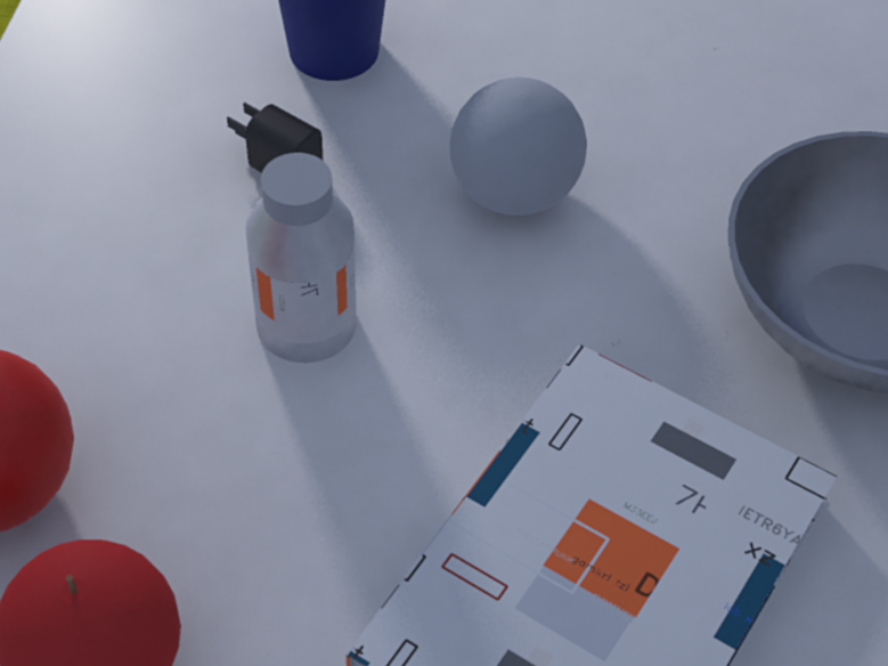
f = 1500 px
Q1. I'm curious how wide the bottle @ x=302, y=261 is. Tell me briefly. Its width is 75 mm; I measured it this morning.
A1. 75 mm wide.

